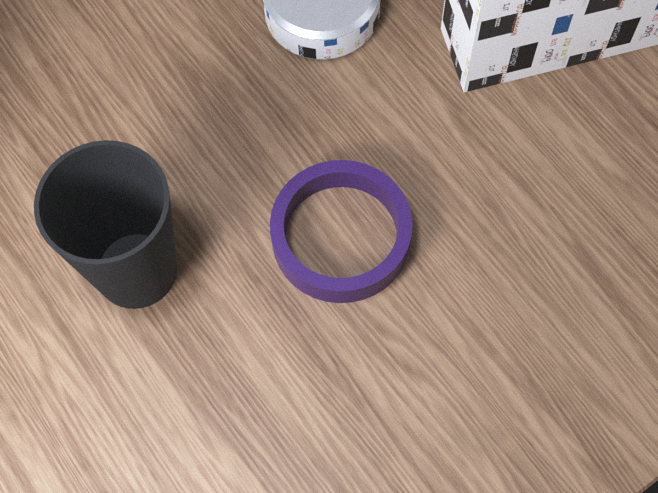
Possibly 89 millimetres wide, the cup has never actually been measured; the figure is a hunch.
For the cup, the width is 76 millimetres.
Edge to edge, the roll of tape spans 93 millimetres.
